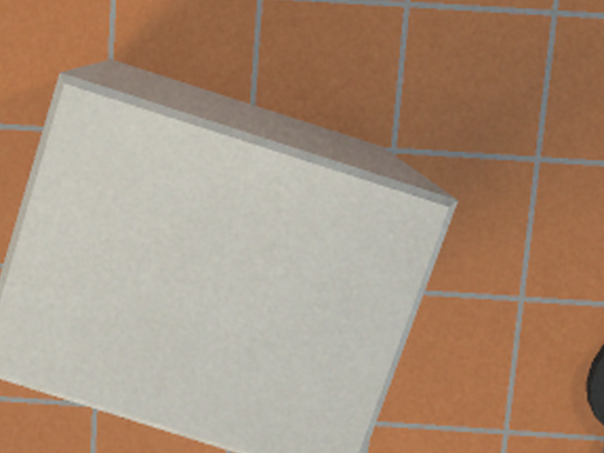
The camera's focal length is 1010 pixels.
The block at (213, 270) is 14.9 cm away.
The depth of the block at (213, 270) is 14.9 cm.
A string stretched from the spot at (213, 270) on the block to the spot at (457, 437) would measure 10.6 cm.
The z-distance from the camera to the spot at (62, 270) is 14.7 cm.
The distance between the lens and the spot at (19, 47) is 21 cm.
